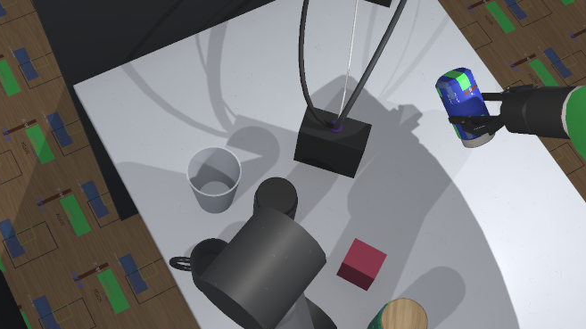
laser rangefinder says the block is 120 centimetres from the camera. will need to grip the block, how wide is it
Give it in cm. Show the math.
Depth: about 120.0 cm, as given
Edge pixels: (345, 256), (377, 273)
Size in the image = sqrt((377 - 345)^2 + (273 - 256)^2) = 36 px
Focal length: about 730 px
Physical size = depth * size in the image / focal length = 120.0 * 36 / 730 = 5.9 cm
